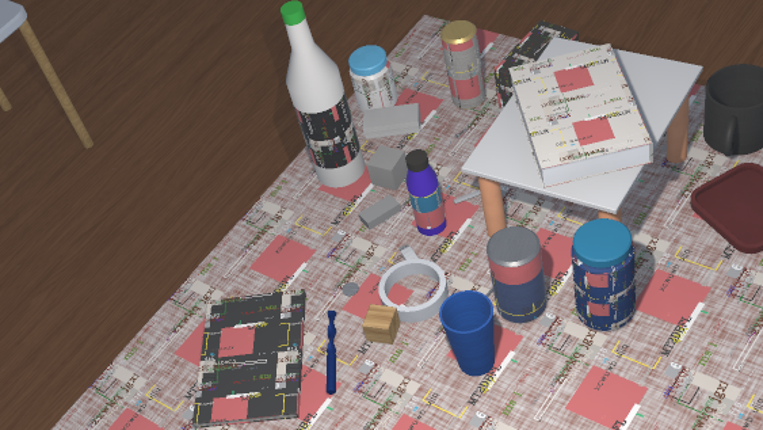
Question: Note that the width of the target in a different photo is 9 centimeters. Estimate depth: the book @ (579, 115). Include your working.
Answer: Physical span ≈ 14.0 cm
Opposite edges: (524, 129), (634, 101)
Span in the image = √((634 − 524)² + (129 − 101)²) = 114 px
Focal length ≈ 1080 px
Distance from the camera = focal length × physical span / span in the image = 1080 × 14.0 / 114 = 132.6 cm
